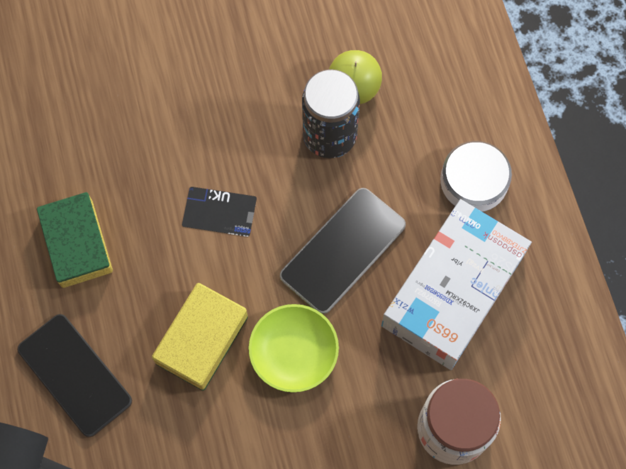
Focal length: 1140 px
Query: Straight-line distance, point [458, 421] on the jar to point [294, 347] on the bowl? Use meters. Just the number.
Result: 0.23
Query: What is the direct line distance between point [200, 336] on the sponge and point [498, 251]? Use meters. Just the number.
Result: 0.37
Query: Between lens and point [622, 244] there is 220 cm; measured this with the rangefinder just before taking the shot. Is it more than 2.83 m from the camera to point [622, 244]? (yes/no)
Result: No
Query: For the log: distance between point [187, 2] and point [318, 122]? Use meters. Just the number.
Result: 0.3
